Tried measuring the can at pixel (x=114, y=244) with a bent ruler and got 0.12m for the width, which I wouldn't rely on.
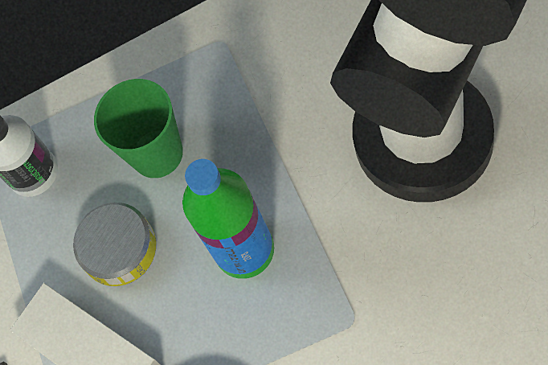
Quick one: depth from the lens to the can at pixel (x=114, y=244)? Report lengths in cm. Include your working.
Physical span ≈ 8.9 cm
Edge pixels: (86, 215), (144, 273)
Apparent span = √((144 - 86)² + (273 - 215)²) = 82 px
Focal length ≈ 1060 px
Distance from the camera = focal length · physical span / apparent span = 1060 · 8.9 / 82 = 115.0 cm
